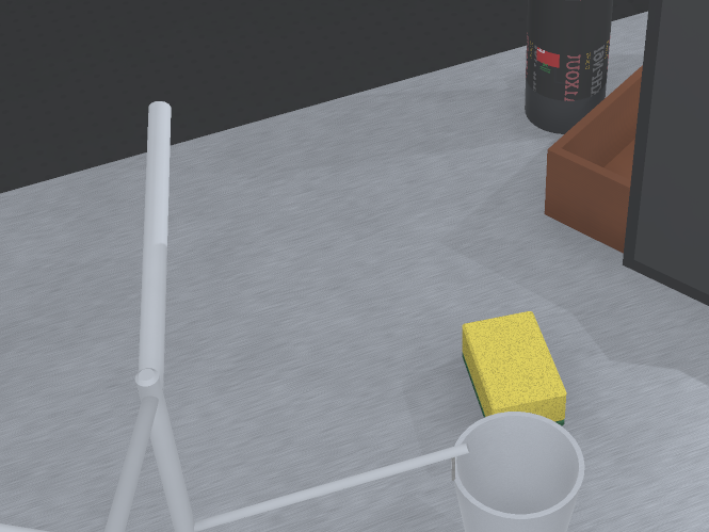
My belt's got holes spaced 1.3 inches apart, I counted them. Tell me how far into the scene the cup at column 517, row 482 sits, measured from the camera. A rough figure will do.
31 inches.
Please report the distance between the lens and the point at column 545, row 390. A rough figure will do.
40 inches.
